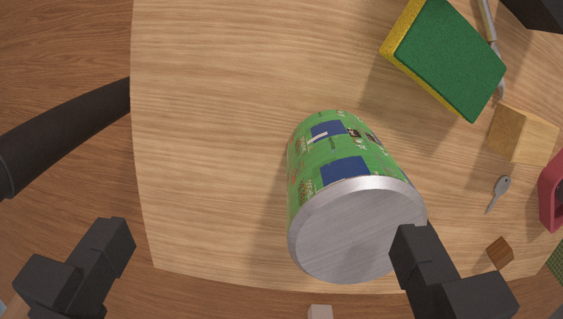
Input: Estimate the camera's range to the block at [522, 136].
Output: 16cm, roughly.
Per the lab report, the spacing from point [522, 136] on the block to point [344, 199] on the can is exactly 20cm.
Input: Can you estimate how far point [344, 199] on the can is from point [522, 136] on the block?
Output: I get 20cm.
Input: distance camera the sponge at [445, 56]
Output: Depth: 15cm.
